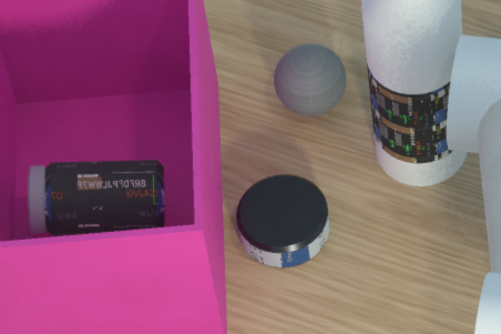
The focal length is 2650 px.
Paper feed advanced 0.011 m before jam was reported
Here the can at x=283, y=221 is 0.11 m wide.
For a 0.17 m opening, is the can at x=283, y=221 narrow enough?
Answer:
Yes
